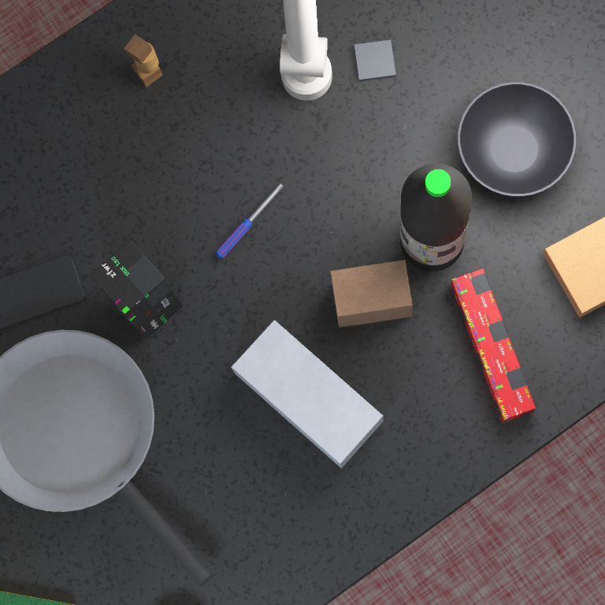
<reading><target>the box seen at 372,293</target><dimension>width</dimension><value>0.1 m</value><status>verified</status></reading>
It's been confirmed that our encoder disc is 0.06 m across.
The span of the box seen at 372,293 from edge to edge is 0.1 m.
